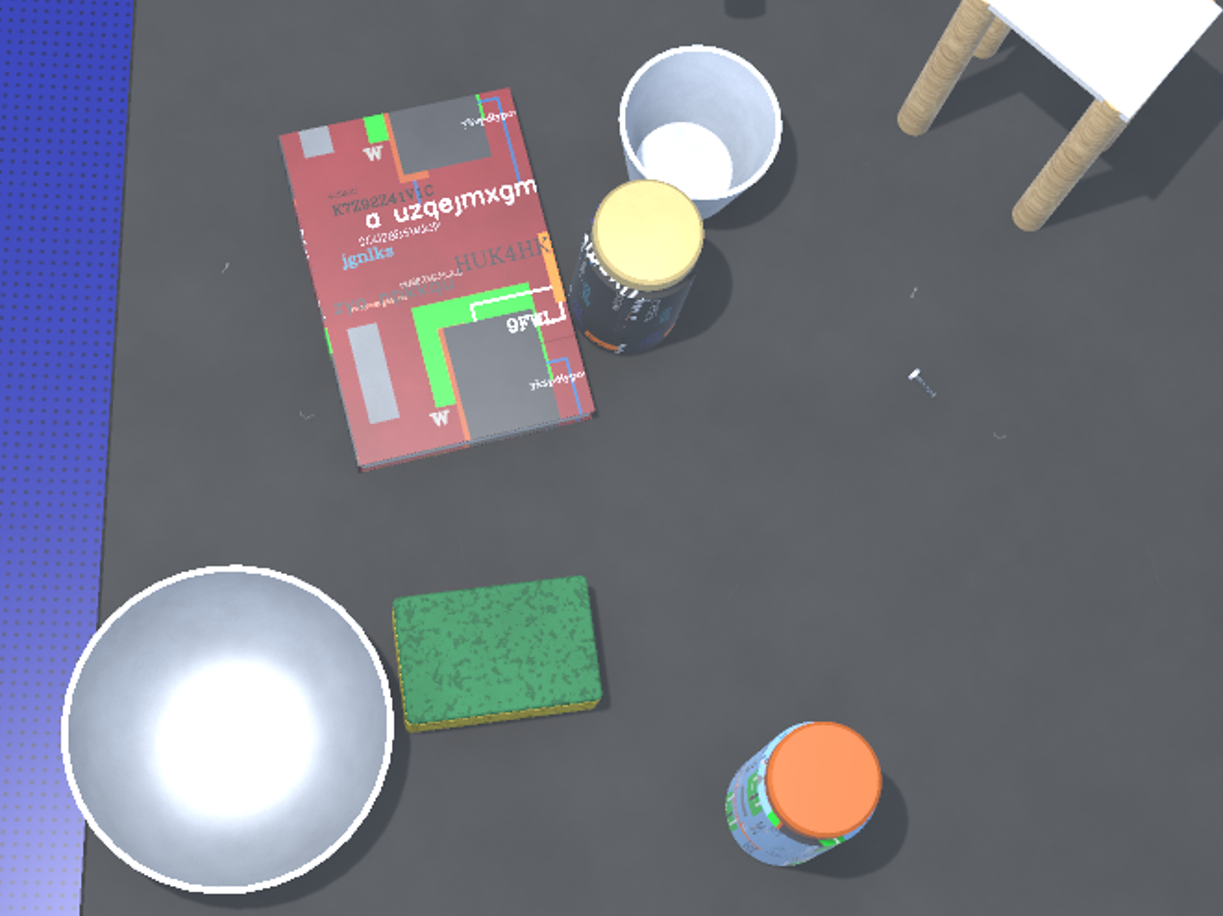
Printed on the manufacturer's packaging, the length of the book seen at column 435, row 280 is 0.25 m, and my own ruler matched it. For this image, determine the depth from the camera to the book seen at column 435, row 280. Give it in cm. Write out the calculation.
Physical span = 25.0 cm, as given
Opposite edges: (396, 111), (477, 444)
Apparent span = sqrt((477 - 396)^2 + (444 - 111)^2) = 343 px
Focal length: about 2750 px
Depth = focal length * physical span / apparent span = 2750 * 25.0 / 343 = 200.4 cm
